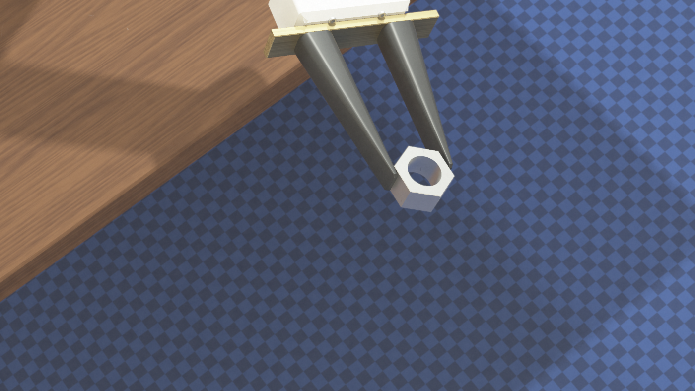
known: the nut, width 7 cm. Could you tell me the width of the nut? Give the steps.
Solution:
Real size = 7.0 cm (your figure)
There's nothing to calculate: the width is 7.0 cm.
